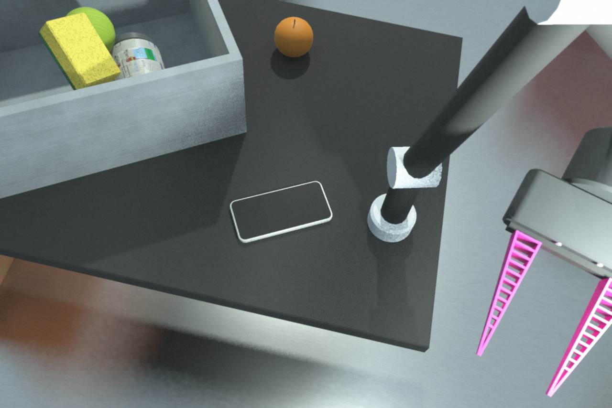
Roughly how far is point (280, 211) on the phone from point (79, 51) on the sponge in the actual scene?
0.358 metres
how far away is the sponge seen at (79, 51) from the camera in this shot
0.76 metres
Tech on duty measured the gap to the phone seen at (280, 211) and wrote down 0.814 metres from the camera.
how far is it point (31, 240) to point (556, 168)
1.555 metres
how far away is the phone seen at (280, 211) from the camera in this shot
0.814 metres
